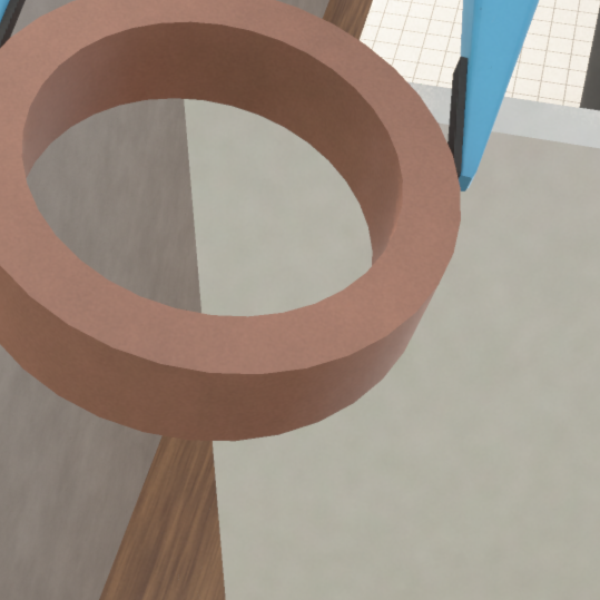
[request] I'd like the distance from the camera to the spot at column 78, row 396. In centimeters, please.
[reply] Close to 24.2 centimetres.
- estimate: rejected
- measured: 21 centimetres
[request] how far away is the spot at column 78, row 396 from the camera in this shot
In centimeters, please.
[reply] That's 21 centimetres.
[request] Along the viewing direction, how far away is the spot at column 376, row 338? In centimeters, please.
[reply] Depth: 20.7 centimetres.
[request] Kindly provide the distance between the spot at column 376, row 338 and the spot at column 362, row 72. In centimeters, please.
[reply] 5.9 centimetres
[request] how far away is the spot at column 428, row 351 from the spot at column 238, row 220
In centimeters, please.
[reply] It comes to 8.7 centimetres.
